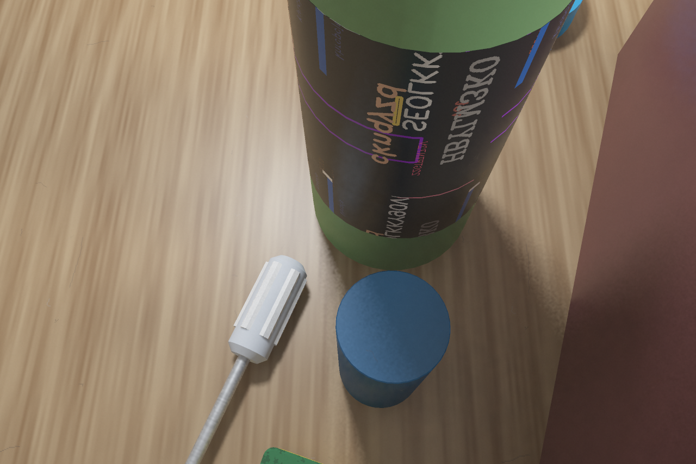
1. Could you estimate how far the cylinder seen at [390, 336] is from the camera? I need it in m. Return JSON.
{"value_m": 0.174}
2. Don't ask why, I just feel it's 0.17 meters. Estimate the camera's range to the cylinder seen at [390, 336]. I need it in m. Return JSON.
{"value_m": 0.174}
